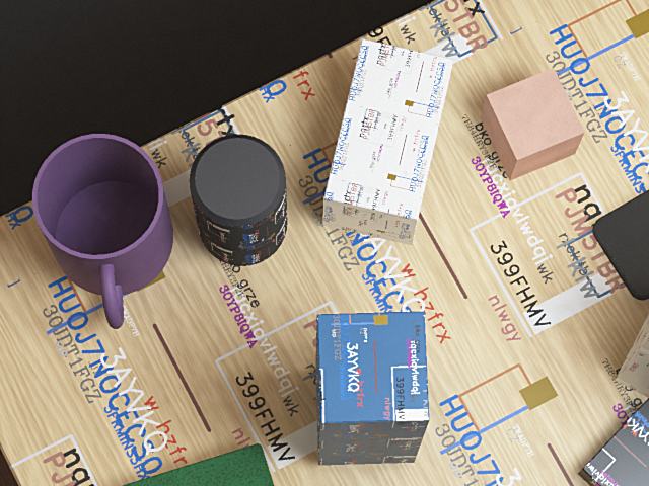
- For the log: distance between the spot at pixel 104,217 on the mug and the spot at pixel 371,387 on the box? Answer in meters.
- About 0.31 m.
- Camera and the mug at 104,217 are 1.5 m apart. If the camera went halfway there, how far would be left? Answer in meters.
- 0.75 m.
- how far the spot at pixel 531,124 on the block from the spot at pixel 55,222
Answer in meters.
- About 0.36 m.
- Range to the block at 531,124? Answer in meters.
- About 1.47 m.
